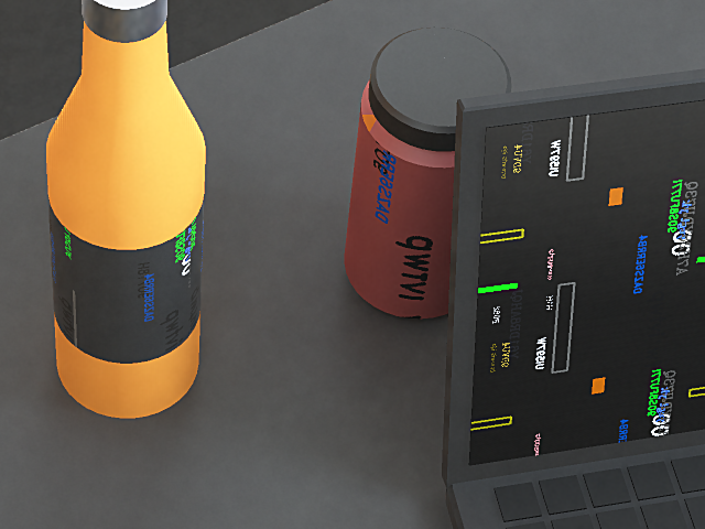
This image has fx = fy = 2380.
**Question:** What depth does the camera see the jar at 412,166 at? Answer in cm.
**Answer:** ~94.8cm.

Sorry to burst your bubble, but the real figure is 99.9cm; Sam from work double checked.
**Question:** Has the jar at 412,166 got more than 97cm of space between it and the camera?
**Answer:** Yes.

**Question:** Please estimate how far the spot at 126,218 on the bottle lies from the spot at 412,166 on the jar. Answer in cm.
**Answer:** ~13.3cm.

